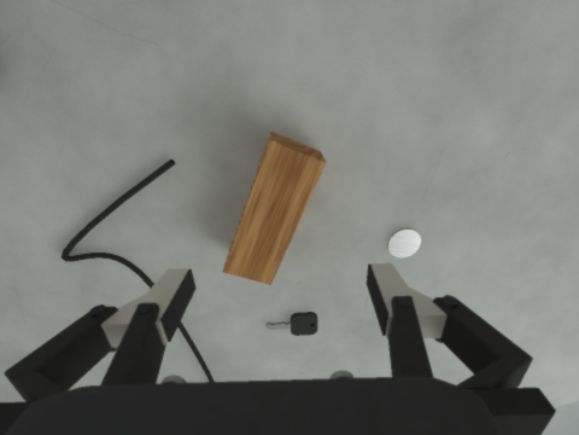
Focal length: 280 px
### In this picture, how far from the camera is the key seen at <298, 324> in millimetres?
Around 243 mm.

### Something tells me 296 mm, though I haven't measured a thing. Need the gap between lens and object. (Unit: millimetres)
243 mm, roughly.

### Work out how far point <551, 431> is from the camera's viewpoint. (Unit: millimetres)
Roughly 1608 mm from the viewpoint.

